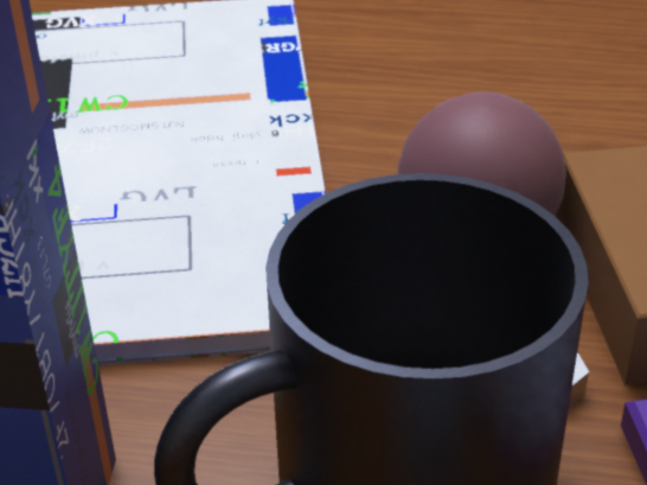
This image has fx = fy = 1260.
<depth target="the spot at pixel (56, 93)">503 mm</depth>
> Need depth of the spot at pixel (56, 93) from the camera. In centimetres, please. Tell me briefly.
The camera is separated from the spot at pixel (56, 93) by 50.3 centimetres.
